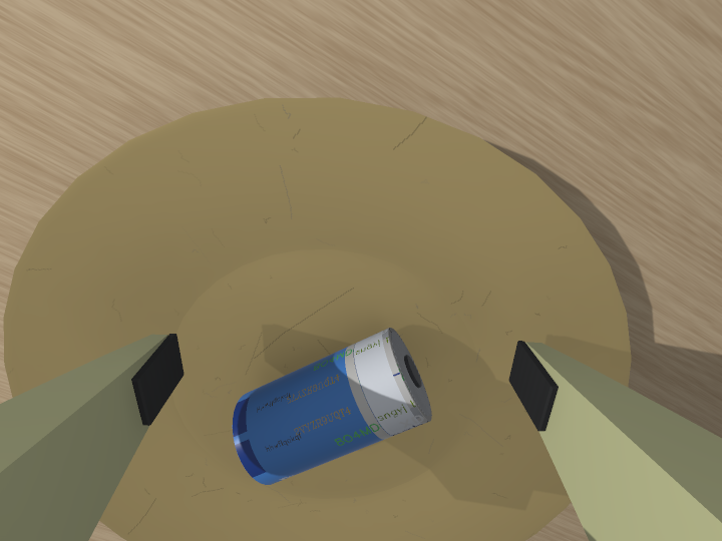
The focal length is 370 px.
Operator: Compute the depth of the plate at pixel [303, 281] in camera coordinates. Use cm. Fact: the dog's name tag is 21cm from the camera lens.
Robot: 13.1cm.
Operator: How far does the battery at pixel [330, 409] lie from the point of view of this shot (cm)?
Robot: 11.5cm.
